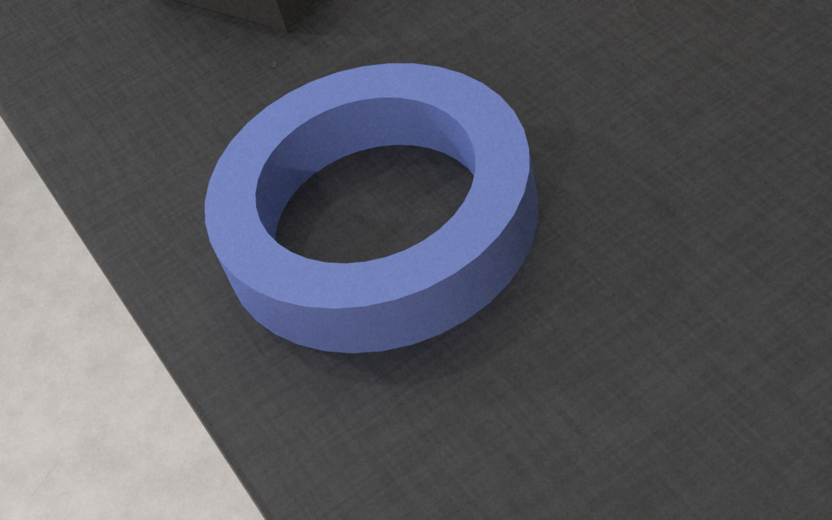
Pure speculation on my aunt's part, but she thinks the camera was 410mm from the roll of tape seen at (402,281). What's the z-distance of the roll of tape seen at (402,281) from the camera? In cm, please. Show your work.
True span ~ 10.8 cm
Edge pixels: (213, 248), (532, 169)
Span in pixels = sqrt((532 - 213)**2 + (248 - 169)**2) = 329 px
Focal length ~ 1230 px
Distance = focal length * true span / span in pixels = 1230 * 10.8 / 329 = 40.4 cm
